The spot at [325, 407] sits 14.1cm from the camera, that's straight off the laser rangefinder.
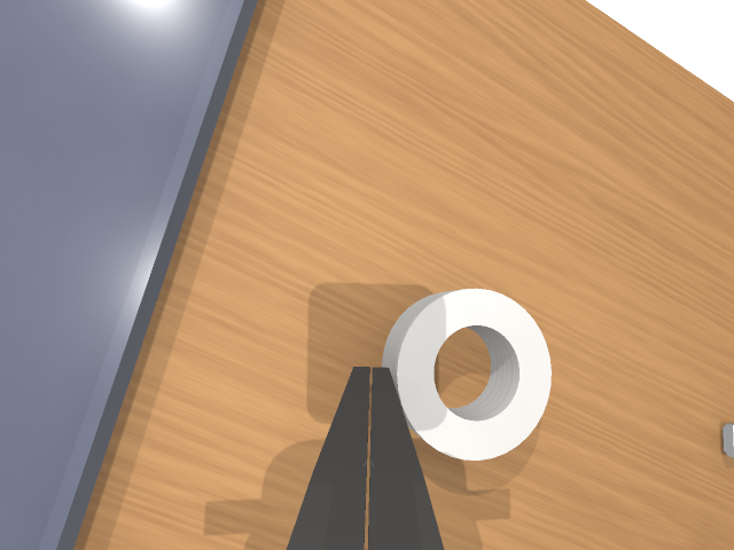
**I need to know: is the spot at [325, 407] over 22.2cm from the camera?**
nope

